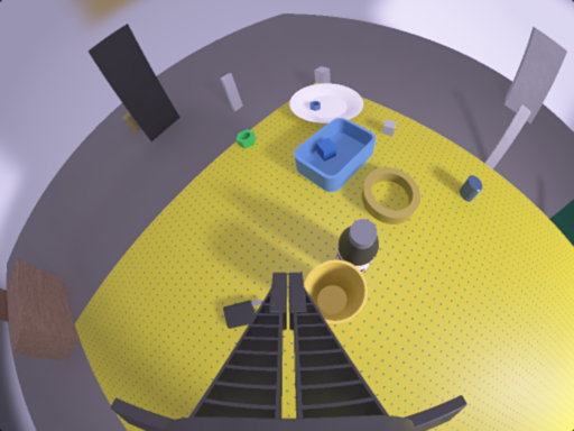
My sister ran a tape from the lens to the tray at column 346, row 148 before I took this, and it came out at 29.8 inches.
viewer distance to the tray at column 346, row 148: 29.8 inches
